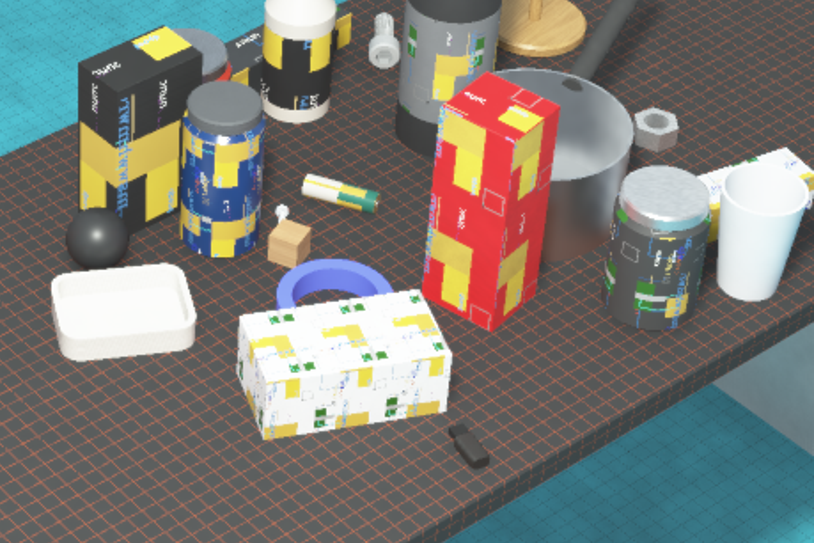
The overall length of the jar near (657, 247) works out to 14 centimetres.
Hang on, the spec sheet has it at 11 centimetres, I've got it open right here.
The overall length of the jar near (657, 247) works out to 11 centimetres.
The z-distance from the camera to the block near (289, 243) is 188 centimetres.
